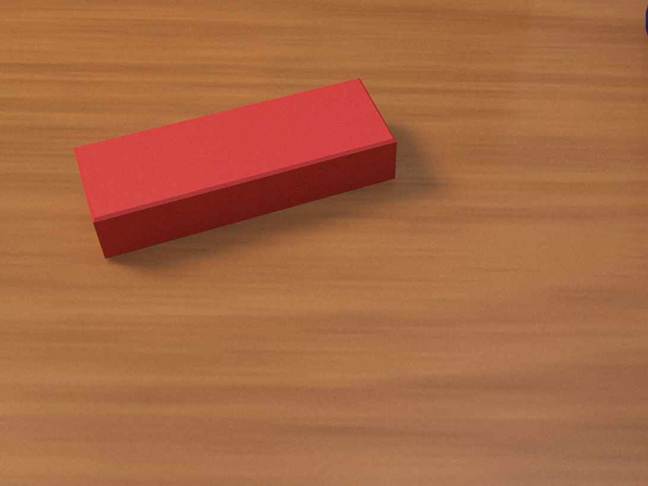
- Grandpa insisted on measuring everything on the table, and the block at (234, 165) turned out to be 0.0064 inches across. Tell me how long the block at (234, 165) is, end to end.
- 3.3 inches.
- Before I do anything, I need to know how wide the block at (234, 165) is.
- I think there's been a mix-up: it looks like 1.3 inches, not 0.0064 inches.
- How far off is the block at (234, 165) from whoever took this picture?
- 9.6 inches.
